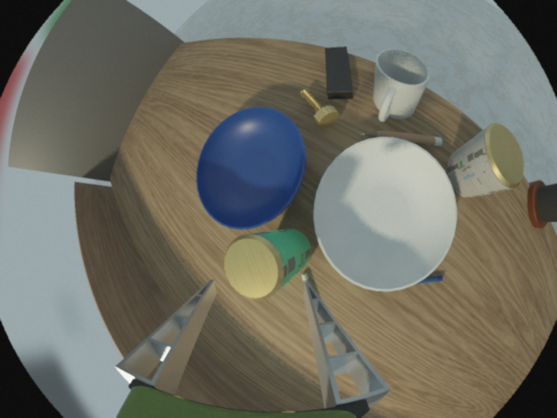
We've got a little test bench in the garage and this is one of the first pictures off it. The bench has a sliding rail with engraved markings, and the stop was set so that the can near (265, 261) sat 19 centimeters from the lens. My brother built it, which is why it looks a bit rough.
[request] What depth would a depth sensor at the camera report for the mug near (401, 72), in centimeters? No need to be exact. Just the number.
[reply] 22
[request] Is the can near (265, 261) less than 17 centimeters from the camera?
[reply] No
